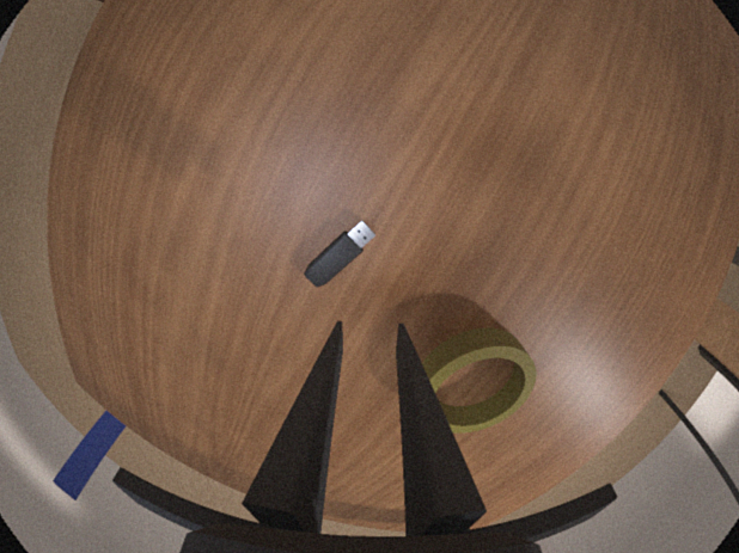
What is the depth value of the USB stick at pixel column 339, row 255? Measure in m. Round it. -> 0.16 metres
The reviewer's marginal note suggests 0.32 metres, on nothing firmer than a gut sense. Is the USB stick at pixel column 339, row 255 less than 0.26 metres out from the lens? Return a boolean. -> true
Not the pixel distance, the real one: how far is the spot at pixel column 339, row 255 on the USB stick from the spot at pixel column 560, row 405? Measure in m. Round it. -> 0.28 metres
